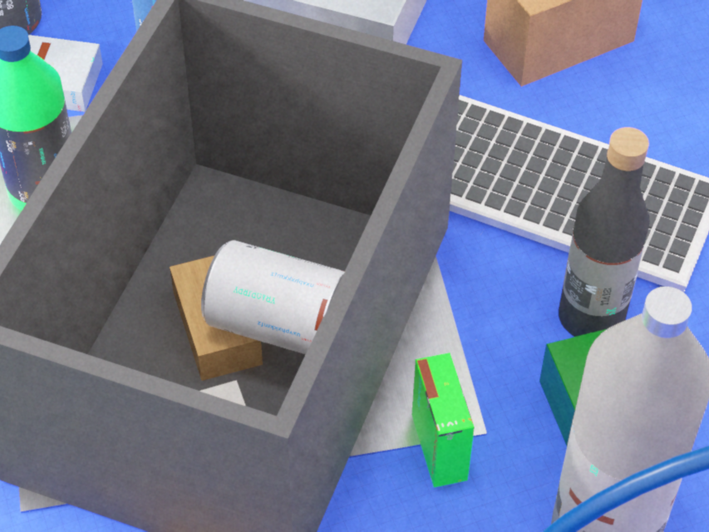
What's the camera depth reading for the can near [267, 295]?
129.1cm
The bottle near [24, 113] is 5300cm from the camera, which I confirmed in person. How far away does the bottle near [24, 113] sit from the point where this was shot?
It looks closer to 137.3cm, so I'd double-check that 5300cm.
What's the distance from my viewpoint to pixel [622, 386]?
107.9cm
